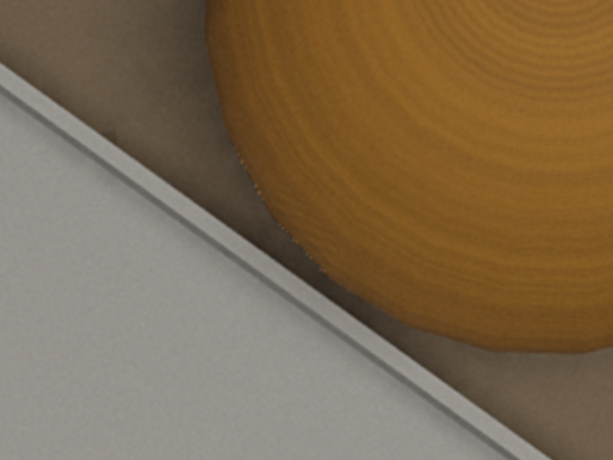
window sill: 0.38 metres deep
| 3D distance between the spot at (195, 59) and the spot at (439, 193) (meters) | 0.08 |
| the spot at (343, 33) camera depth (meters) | 0.357 |
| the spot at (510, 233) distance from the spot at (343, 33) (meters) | 0.03 |
